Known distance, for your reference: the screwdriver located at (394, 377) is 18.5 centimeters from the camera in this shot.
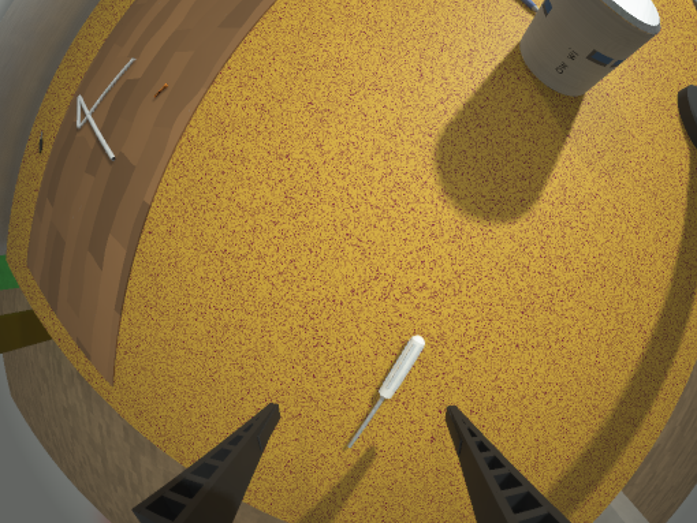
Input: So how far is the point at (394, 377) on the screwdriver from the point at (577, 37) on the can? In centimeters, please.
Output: approx. 26.4 centimeters
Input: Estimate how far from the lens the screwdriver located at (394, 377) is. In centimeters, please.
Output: 18.5 centimeters
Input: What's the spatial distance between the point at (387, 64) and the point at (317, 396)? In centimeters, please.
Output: approx. 26.2 centimeters
